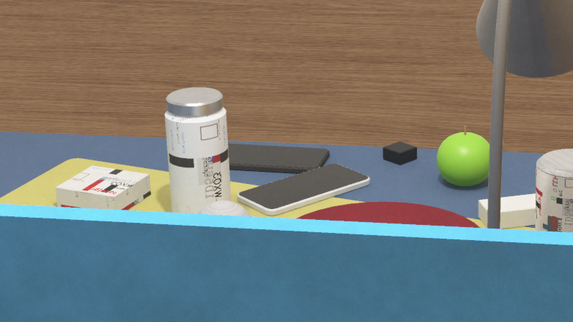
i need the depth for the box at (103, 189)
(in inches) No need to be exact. 68
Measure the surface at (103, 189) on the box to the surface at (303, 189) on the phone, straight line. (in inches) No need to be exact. 9
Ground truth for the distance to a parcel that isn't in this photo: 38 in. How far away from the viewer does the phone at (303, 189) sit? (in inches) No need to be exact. 68
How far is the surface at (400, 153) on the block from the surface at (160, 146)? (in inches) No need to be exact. 12
